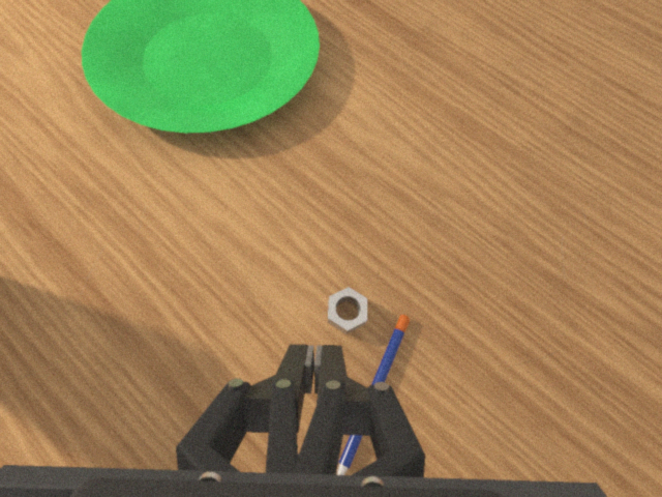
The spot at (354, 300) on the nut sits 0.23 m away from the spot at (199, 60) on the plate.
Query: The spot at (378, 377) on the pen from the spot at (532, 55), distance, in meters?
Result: 0.3
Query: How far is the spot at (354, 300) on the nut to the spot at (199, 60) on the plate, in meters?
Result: 0.23
